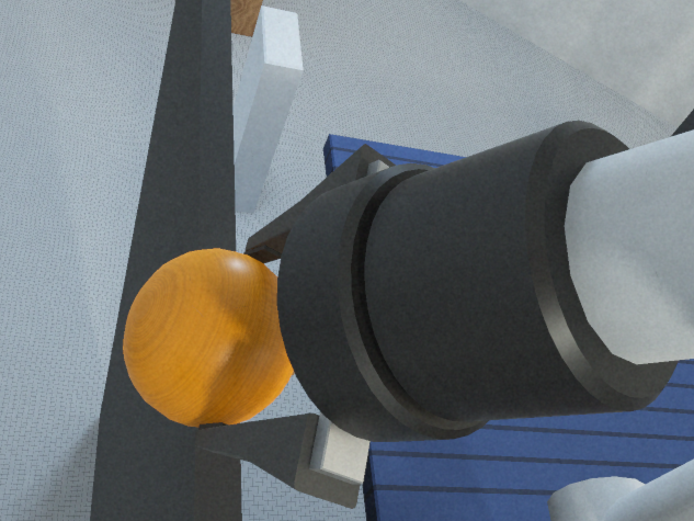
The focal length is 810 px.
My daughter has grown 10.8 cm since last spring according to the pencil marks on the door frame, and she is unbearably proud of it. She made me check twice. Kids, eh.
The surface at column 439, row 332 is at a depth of 19.9 cm.
